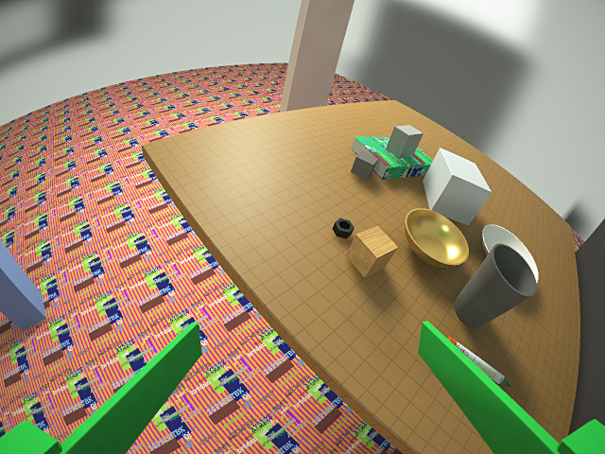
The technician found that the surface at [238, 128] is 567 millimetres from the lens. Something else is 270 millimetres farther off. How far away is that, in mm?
837

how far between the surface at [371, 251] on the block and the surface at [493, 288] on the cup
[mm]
160

